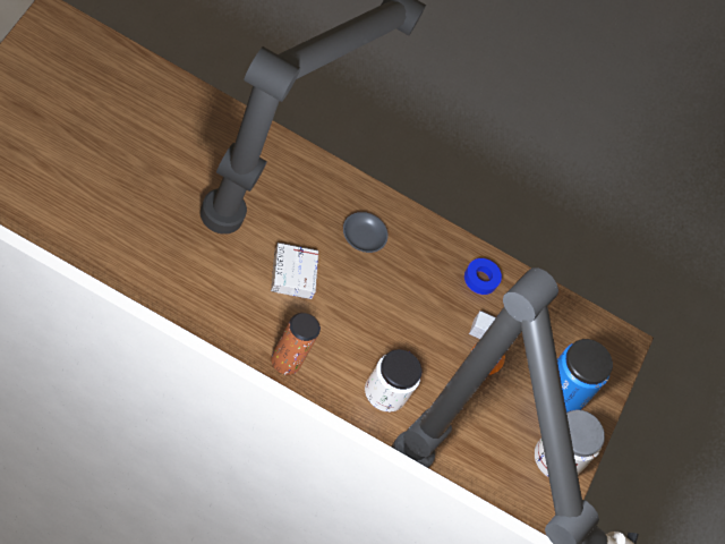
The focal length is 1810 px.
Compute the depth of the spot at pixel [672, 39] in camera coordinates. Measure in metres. 4.87
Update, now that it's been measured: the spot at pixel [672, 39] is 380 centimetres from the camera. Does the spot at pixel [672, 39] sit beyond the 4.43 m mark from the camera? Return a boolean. false
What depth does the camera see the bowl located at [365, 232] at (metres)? 2.54
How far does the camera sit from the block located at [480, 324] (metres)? 2.49
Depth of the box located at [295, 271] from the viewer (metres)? 2.45
